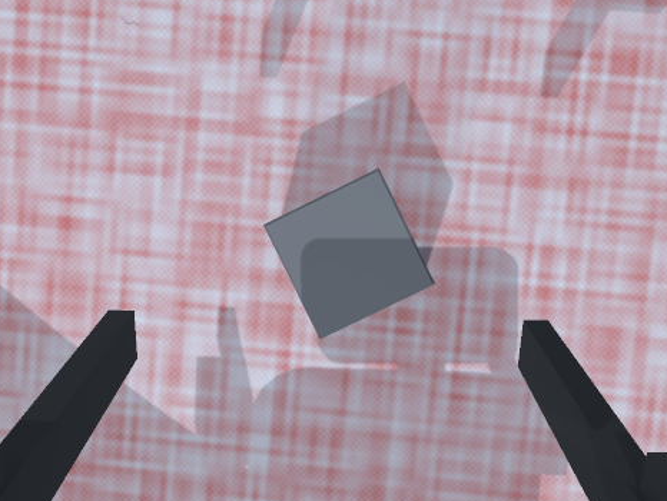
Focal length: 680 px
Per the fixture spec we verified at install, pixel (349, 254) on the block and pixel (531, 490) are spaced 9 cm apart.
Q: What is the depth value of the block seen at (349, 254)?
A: 15.7 cm
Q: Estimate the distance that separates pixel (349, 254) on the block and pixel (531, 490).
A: 9 cm
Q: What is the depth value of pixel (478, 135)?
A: 18.3 cm
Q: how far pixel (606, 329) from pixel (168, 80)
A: 13.8 cm
